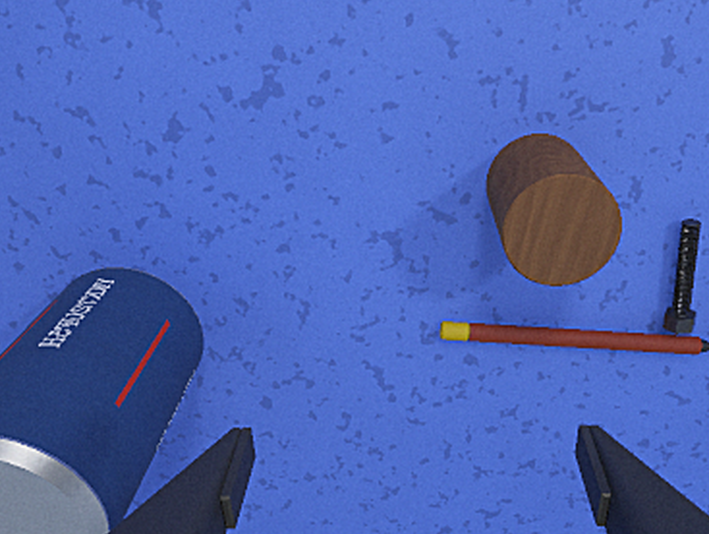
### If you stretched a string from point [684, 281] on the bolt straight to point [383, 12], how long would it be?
approximately 16.6 cm

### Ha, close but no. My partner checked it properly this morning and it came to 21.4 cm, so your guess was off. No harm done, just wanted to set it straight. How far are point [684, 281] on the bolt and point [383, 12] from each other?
21.4 cm

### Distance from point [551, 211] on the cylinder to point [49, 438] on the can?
approximately 22.1 cm

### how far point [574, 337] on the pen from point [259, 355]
approximately 18.6 cm

